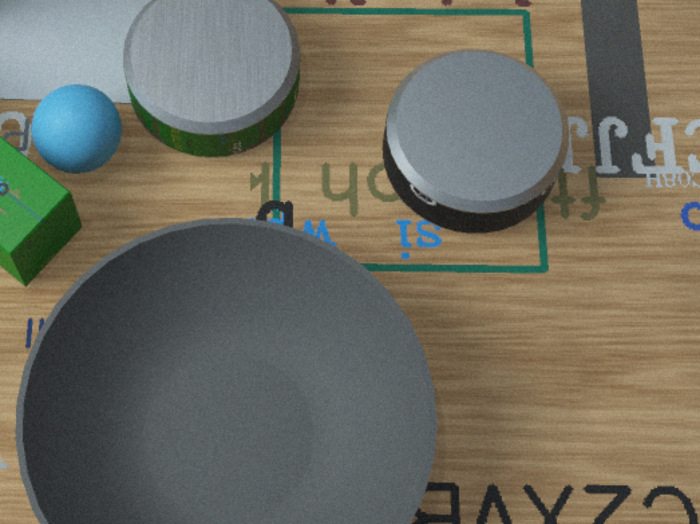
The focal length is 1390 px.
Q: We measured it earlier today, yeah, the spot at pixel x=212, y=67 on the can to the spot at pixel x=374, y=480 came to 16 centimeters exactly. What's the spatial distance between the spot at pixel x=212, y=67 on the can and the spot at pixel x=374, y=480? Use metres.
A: 0.16 meters
